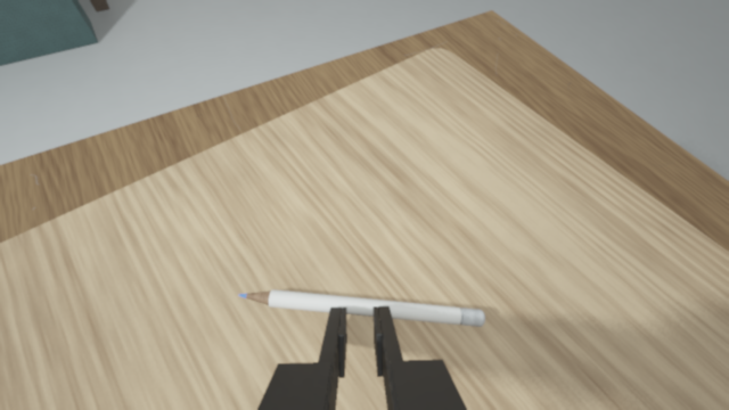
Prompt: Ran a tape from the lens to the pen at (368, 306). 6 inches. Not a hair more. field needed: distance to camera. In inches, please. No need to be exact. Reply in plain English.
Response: That's 6 inches.

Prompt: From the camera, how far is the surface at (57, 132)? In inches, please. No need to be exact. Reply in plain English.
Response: 49 inches from the camera.

